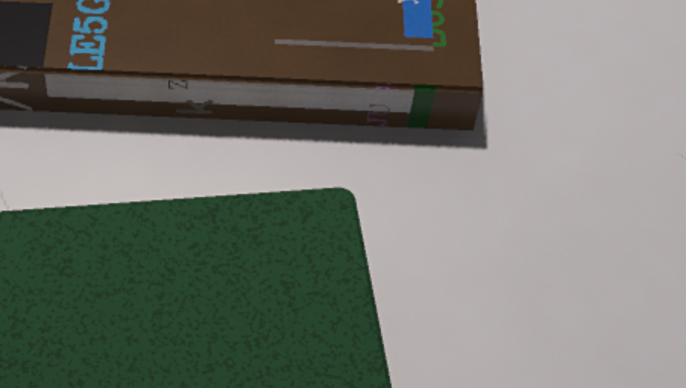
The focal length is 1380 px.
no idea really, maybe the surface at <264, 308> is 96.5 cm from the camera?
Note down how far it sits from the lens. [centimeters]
~24.9 cm
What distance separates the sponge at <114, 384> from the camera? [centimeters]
~23.7 cm
